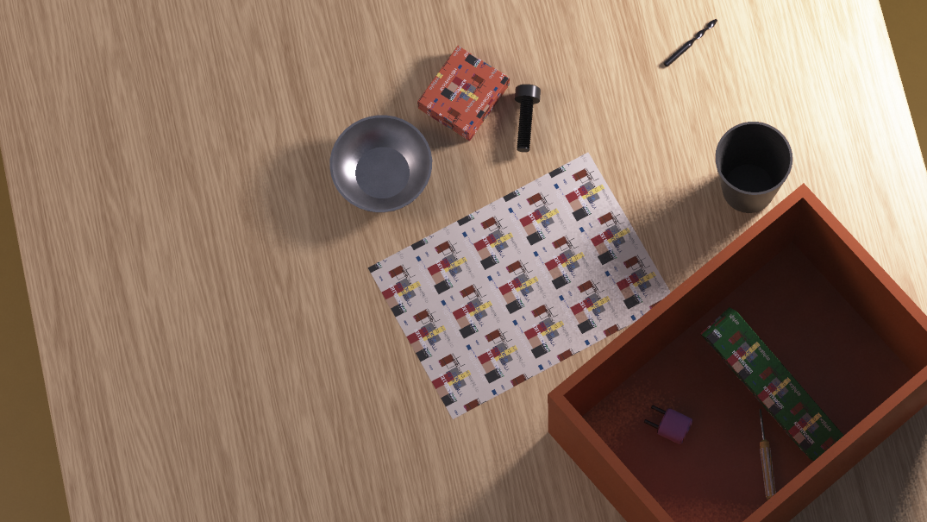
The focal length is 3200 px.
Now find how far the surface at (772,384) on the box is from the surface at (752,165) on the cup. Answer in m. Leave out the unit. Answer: 0.3
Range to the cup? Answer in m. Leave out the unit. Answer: 3.8
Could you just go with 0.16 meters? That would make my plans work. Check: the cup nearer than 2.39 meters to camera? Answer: no
